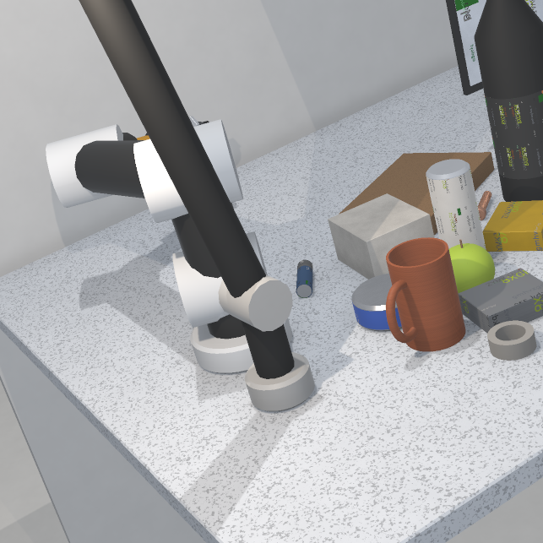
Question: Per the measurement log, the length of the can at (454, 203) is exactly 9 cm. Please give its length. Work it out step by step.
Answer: True span = 9.0 cm (from the question)
No estimate is needed, so the answer is 9.0 cm.
